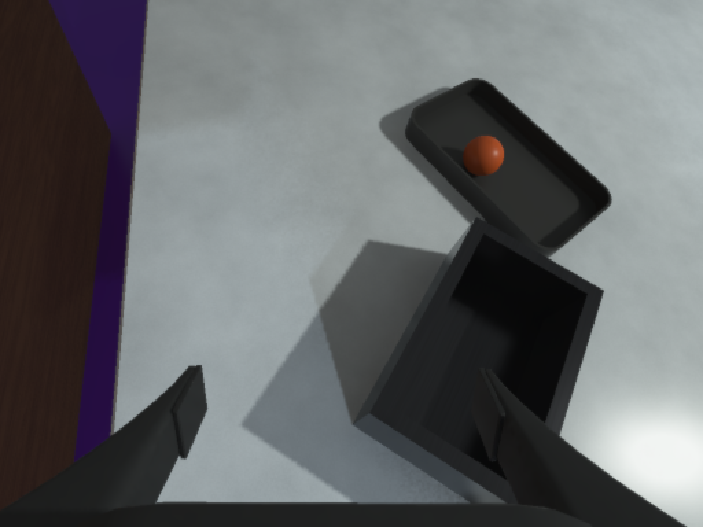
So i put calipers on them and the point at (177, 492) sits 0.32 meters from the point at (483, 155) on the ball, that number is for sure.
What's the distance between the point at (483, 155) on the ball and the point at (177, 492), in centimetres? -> 32 cm
